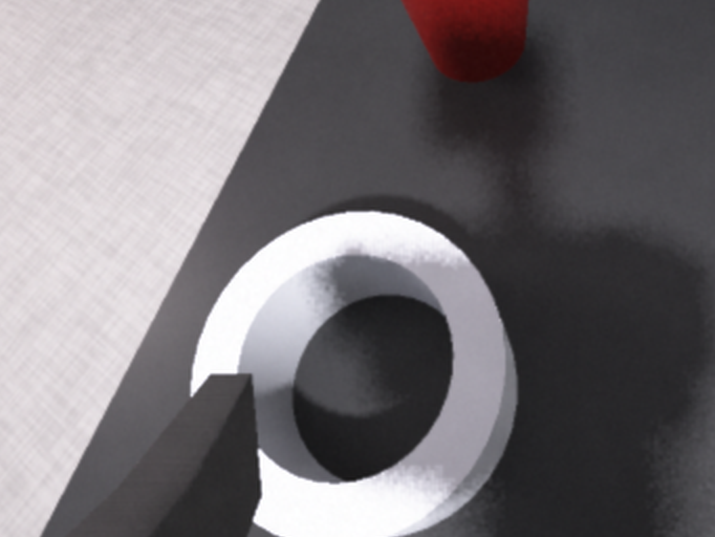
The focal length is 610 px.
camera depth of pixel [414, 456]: 7.6 inches.
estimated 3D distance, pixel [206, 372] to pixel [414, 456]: 3.1 inches.
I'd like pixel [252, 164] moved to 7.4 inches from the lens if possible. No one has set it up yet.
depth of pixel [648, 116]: 10.1 inches.
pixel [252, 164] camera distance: 12.3 inches.
